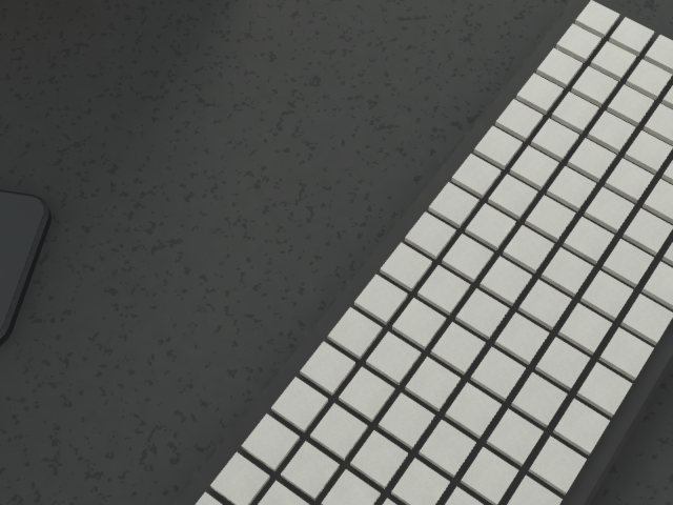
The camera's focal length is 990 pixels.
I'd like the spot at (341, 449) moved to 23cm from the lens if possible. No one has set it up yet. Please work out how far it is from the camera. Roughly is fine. 38cm
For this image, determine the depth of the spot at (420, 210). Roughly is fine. 44cm
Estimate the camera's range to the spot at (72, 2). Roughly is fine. 51cm
